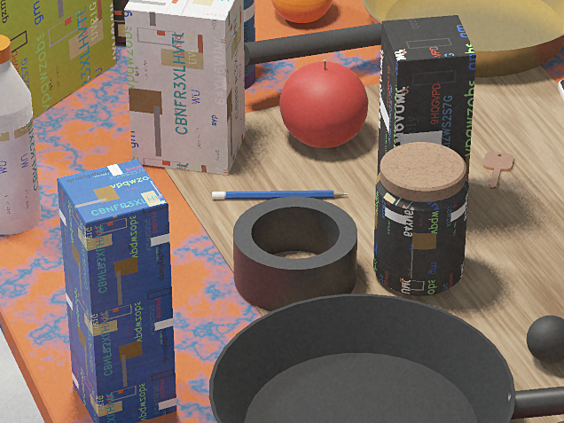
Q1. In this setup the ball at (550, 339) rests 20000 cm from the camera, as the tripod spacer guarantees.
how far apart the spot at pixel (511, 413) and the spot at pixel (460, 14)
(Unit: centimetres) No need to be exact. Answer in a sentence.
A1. The distance is about 69 cm.

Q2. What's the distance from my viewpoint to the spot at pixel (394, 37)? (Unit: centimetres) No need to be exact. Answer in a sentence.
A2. The depth is 182 cm.

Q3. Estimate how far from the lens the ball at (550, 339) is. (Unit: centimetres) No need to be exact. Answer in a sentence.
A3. About 170 cm, going by the photo. Is 20000 cm a typo?

